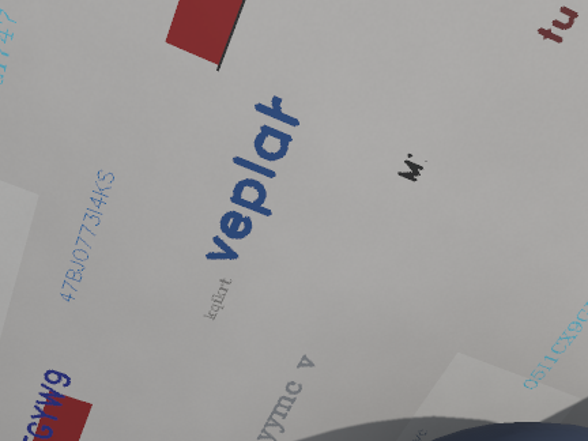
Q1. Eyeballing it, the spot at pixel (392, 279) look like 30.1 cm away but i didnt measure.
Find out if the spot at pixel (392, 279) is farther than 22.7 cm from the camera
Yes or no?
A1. no

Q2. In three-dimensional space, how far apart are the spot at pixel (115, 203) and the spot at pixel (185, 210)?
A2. approx. 1.7 cm

